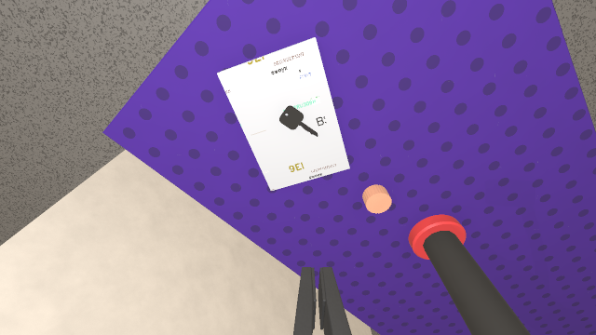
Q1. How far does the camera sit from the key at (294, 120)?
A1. The camera sees the key at (294, 120) at a depth of 13 inches.

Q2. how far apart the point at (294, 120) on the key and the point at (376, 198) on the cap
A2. Measured in 3D, the distance from the point at (294, 120) on the key to the point at (376, 198) on the cap is 7 inches.

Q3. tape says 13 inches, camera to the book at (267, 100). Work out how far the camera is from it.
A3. The range from the camera to the book at (267, 100) is 13 inches.

